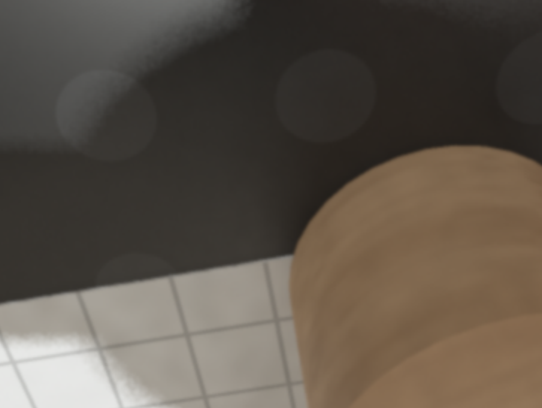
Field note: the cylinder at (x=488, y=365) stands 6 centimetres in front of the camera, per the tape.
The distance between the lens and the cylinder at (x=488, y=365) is 6 centimetres.
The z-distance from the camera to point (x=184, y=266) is 8.7 centimetres.
